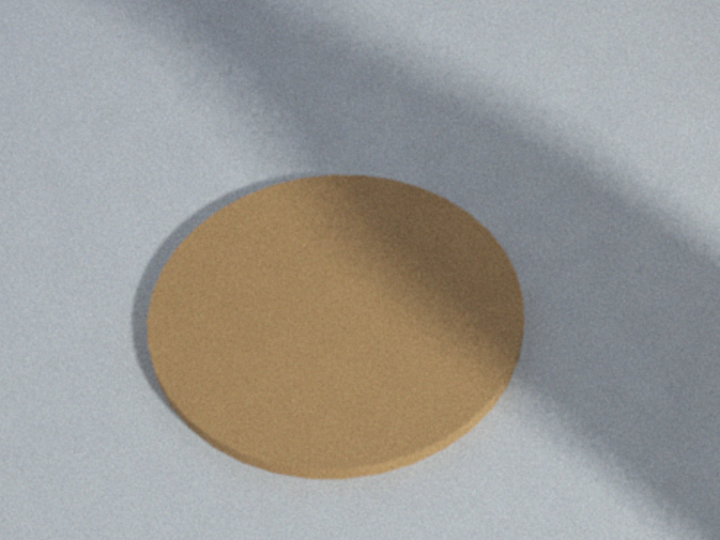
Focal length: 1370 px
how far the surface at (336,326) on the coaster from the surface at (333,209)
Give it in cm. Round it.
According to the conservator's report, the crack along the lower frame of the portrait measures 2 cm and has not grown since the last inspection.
4 cm.
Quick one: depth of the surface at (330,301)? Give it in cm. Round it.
31 cm.
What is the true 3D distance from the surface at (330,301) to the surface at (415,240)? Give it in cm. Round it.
3 cm.
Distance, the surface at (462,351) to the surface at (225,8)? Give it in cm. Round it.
14 cm.
